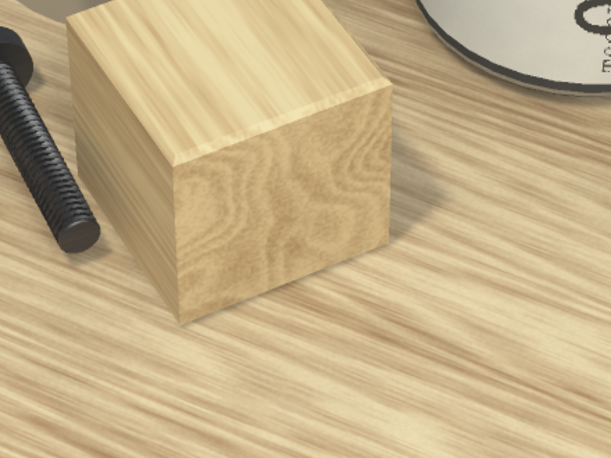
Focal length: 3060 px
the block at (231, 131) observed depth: 48.9 centimetres.
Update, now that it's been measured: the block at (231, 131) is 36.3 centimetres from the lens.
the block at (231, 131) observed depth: 36.3 centimetres.
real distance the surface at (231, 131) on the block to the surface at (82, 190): 4.1 centimetres.
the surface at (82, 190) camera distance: 39.8 centimetres.
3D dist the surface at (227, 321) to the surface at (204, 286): 0.7 centimetres.
